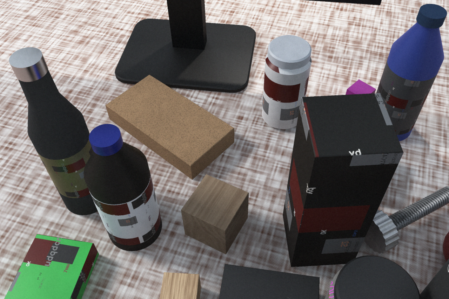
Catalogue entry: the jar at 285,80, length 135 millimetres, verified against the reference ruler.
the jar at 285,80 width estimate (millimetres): 59
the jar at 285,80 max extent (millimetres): 135
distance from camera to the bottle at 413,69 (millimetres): 552
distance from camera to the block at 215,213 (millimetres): 515
